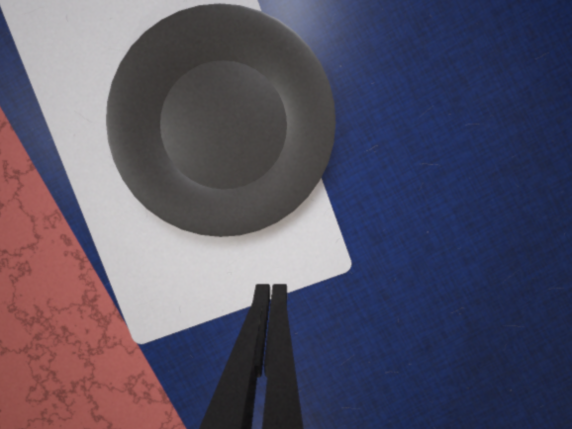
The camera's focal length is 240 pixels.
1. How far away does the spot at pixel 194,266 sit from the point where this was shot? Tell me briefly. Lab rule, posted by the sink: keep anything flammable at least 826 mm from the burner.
The spot at pixel 194,266 sits about 283 mm away.
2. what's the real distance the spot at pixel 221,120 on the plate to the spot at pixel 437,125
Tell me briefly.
roughly 241 mm
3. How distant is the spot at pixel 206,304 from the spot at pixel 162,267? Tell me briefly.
It comes to 67 mm.
